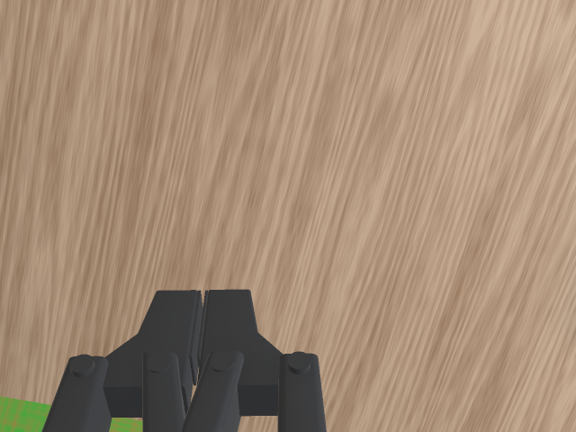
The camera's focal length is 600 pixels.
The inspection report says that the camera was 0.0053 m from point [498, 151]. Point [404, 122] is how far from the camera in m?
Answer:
0.201 m
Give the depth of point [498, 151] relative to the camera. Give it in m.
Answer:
About 0.206 m, going by the photo. Is 0.0053 m a typo?
